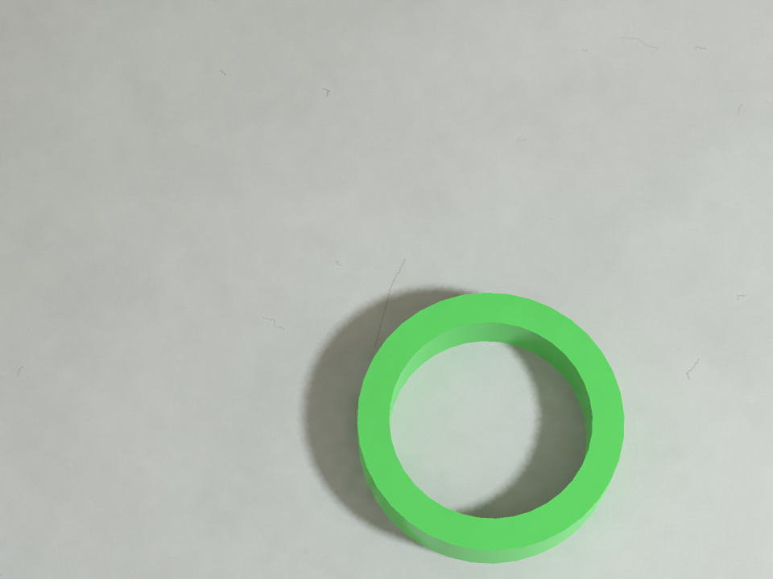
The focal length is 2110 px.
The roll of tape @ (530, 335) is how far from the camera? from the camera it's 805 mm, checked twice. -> 805 mm
